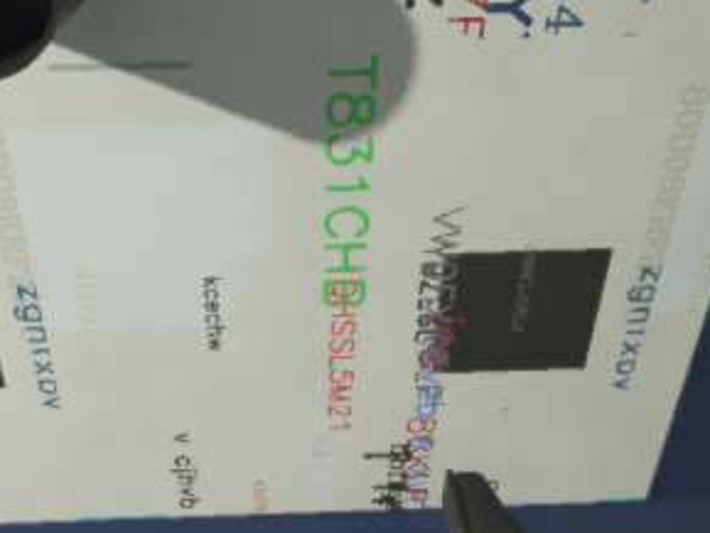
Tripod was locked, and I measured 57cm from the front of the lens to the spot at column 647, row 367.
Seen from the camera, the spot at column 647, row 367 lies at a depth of 57cm.
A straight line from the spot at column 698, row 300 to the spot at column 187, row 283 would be 32.9cm long.
